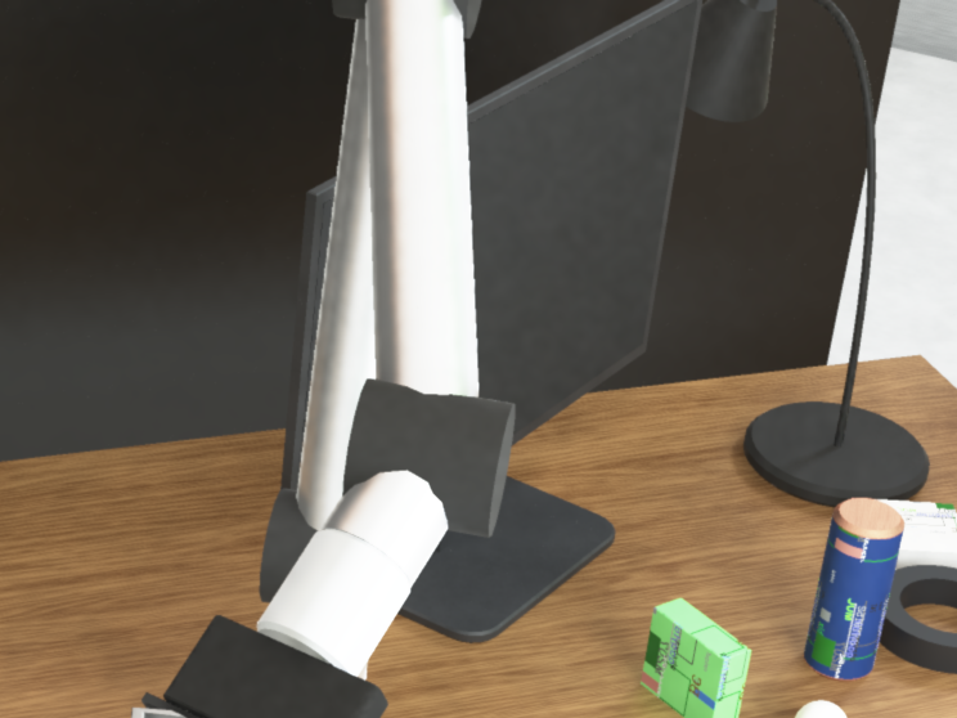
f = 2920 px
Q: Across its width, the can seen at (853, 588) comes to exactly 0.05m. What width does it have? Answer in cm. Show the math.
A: Real size: about 5.0 cm (as stated)
Answer: 5.0 cm
